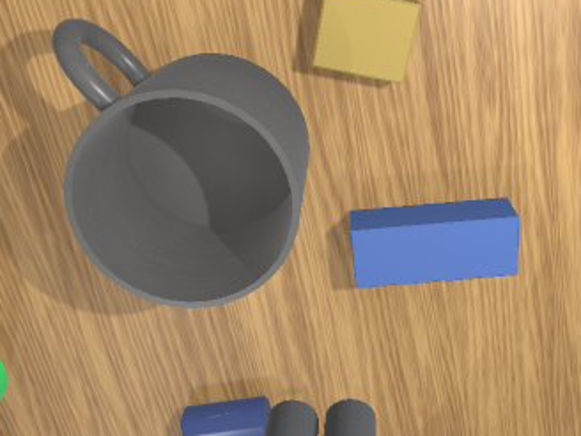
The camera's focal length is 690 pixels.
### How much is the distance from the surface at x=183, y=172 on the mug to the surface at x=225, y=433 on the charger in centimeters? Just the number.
14.9

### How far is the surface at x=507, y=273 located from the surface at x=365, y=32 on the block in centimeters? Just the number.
13.7

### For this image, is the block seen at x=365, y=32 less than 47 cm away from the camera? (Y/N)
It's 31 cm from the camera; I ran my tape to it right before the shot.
Y.

